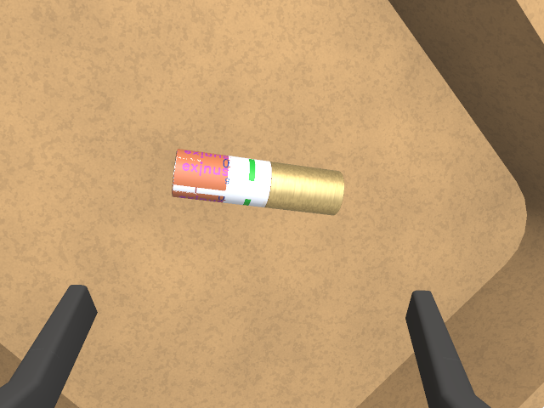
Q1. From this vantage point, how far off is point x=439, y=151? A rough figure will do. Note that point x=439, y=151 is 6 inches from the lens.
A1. 6 inches.

